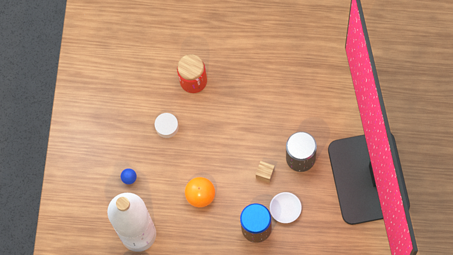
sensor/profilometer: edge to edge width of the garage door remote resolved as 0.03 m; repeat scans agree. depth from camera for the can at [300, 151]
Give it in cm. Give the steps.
Actual size ≈ 7.1 cm
Edge pixels: (286, 151), (316, 152)
Size in pixels = √((316 - 286)² + (152 - 151)²) = 30 px
Focal length ≈ 1240 px
Depth = focal length · actual size / size in pixels = 1240 · 7.1 / 30 = 293.5 cm
